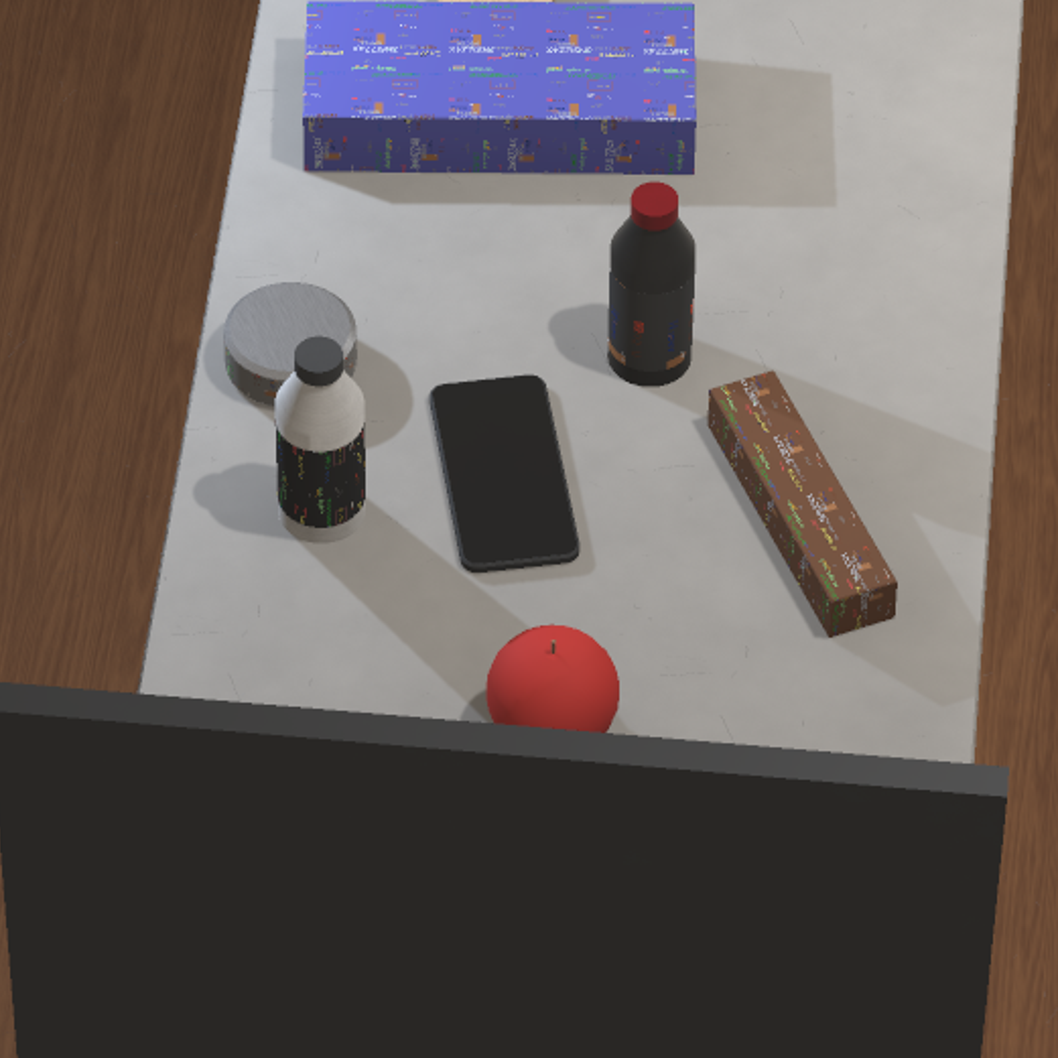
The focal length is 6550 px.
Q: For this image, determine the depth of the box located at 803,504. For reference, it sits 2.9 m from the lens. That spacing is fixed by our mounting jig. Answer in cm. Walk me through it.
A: Depth = 290.0 cm (from the question)
There's nothing to calculate: the depth is 290.0 cm.
